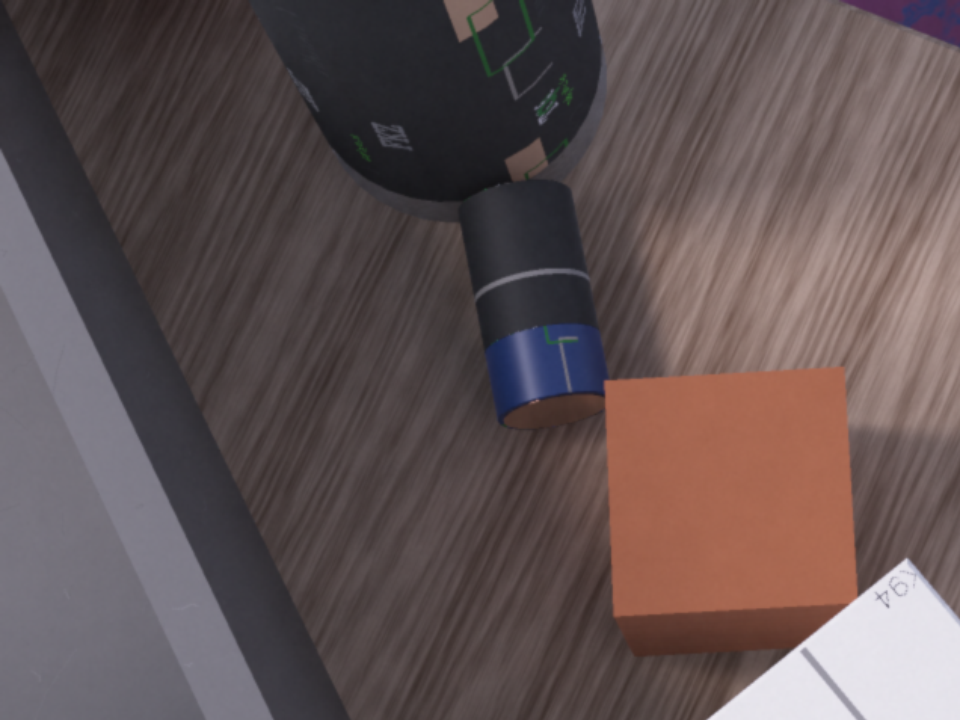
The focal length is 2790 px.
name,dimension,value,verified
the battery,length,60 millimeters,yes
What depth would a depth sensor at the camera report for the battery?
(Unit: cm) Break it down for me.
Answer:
Physical size = 6.0 cm (as stated)
Edge pixels: (512, 183), (558, 425)
Apparent size = sqrt((558 - 512)^2 + (425 - 183)^2) = 246 px
Distance from the camera = focal length * physical size / apparent size = 2790 * 6.0 / 246 = 68.0 cm
